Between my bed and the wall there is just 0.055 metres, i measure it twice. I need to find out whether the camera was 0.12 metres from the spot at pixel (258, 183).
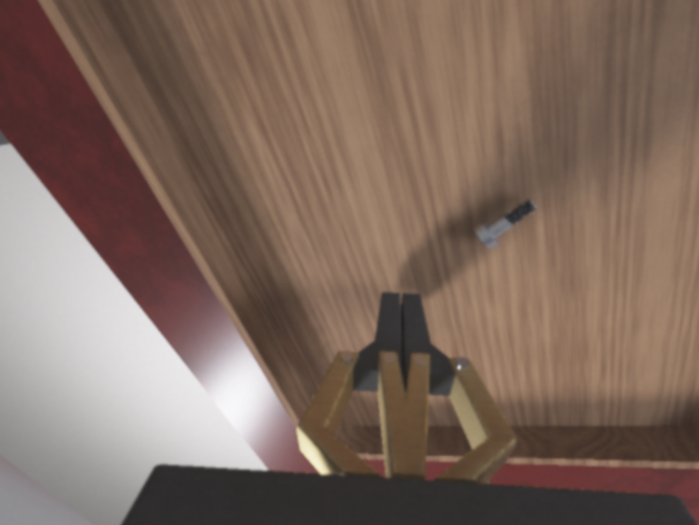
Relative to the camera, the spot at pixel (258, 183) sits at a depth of 0.14 metres.
